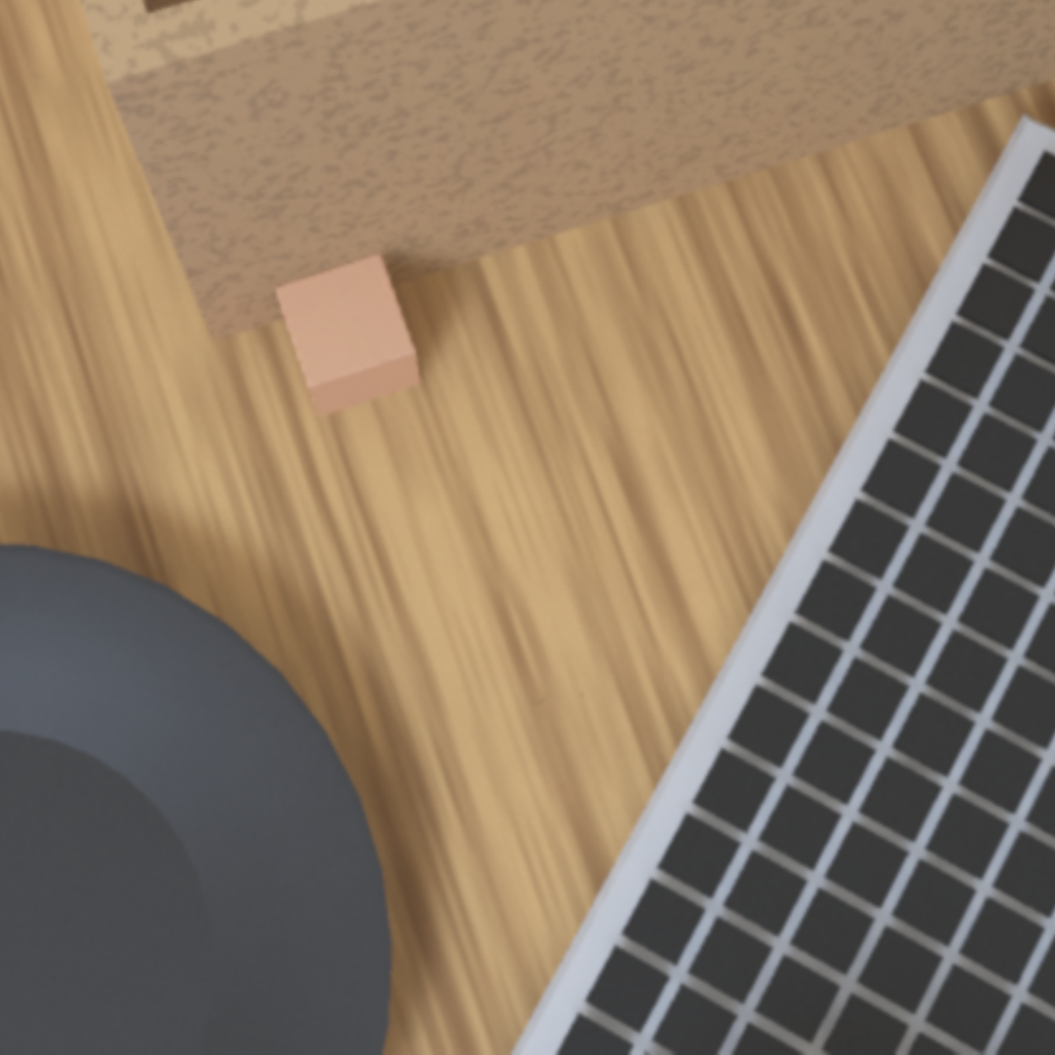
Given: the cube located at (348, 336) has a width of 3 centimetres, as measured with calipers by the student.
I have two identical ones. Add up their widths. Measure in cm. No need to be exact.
6 centimetres.
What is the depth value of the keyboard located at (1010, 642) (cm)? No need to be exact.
57 centimetres.
